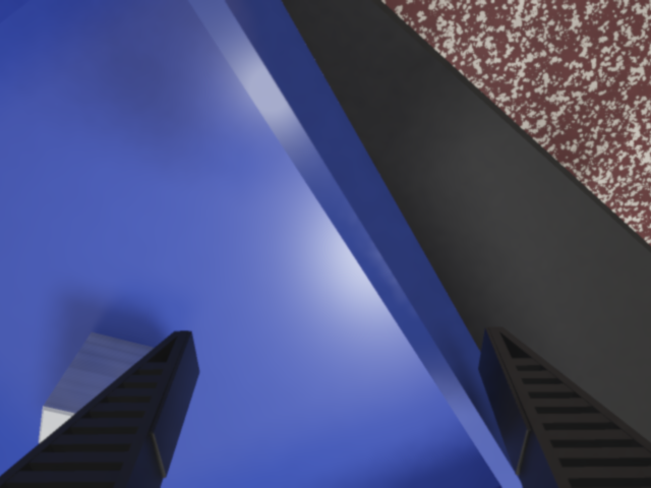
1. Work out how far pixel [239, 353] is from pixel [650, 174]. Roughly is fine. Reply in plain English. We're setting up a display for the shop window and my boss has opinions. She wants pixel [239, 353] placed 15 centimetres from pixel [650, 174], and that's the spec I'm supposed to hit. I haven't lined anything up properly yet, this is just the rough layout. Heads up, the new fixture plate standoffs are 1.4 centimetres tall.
Straight-line distance, pixel [239, 353] to pixel [650, 174]: 90 centimetres.
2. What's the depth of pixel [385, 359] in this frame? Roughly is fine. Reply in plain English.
In camera coordinates, pixel [385, 359] has a depth of 21 centimetres.
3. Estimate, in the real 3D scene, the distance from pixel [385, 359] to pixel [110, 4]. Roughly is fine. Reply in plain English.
The straight-line distance between pixel [385, 359] and pixel [110, 4] is 16 centimetres.
